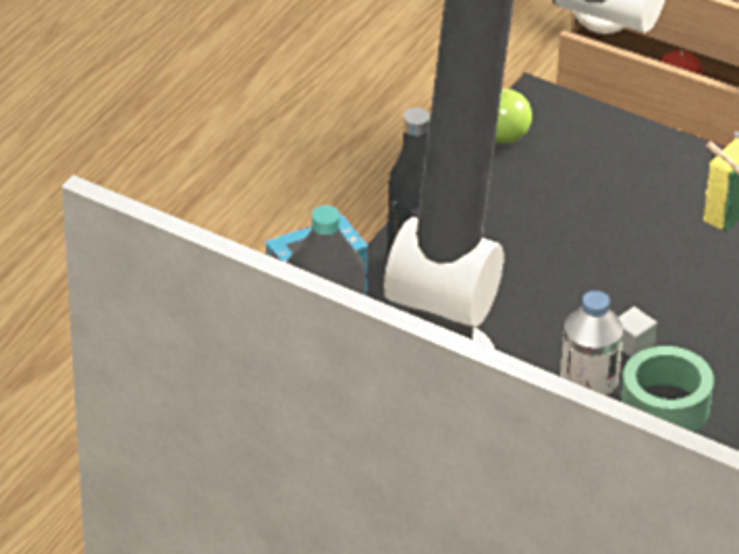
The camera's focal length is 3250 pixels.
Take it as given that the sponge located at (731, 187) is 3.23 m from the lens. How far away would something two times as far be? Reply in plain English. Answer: It works out to 6.46 m.
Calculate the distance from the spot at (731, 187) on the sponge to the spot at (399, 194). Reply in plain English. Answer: The direct distance between the spot at (731, 187) on the sponge and the spot at (399, 194) works out to 0.34 m.
